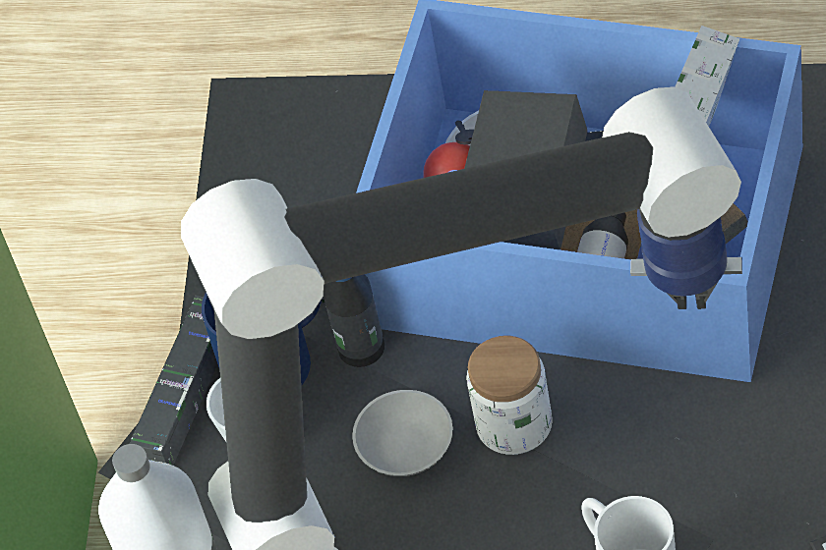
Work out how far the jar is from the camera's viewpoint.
~2.73 m

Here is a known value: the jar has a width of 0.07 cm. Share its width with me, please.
That 0.07 cm doesn't fit this picture. I'd estimate 0.07 m.

